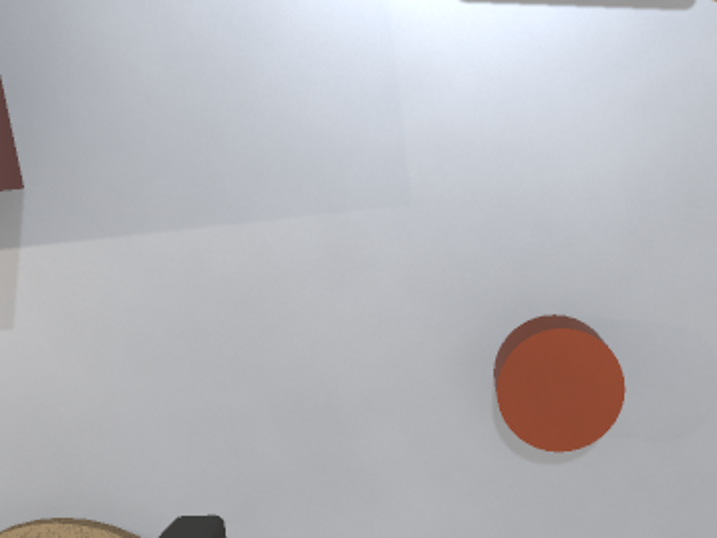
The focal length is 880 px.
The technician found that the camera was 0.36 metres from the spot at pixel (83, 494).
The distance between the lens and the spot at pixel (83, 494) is 0.36 metres.
